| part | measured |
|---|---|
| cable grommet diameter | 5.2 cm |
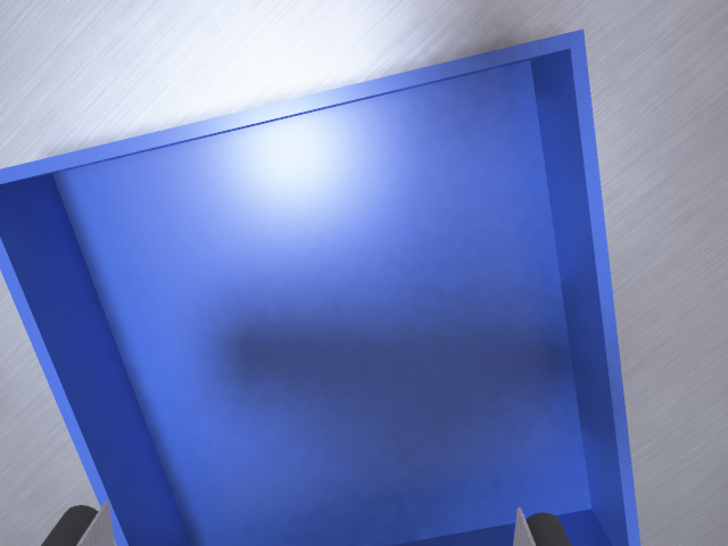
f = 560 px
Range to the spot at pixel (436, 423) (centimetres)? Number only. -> 25.4
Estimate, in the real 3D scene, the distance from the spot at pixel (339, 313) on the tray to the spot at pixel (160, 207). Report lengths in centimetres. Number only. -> 8.4
